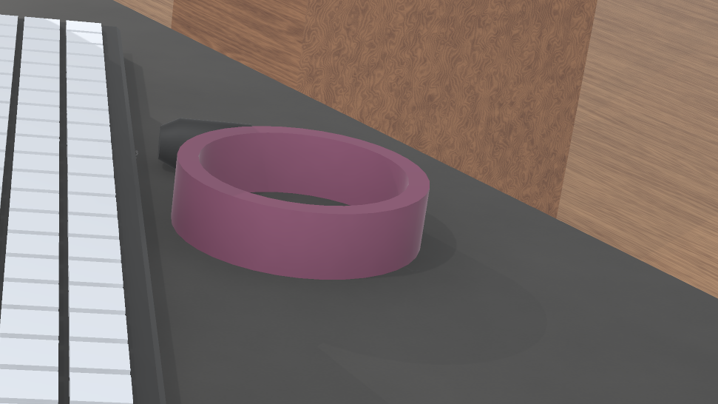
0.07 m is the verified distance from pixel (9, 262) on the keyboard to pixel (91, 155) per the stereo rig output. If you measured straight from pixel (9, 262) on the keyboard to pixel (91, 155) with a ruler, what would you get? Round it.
0.07 m.
